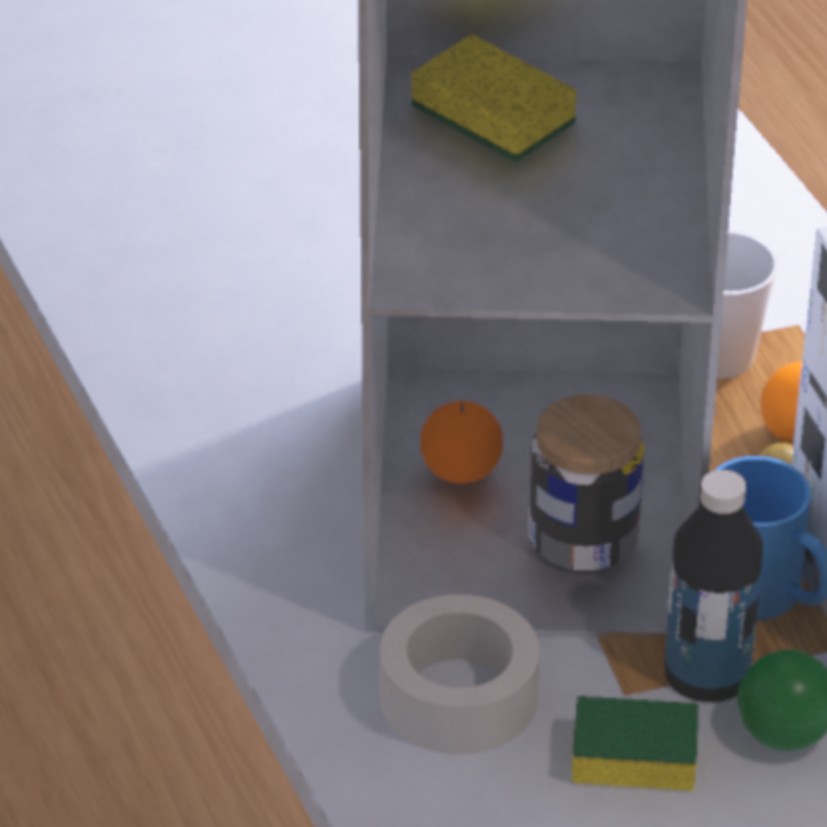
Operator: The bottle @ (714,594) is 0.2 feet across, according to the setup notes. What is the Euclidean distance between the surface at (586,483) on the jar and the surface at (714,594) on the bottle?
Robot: Approx. 0.5 feet.
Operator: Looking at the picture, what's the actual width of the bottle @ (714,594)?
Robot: 0.2 feet.
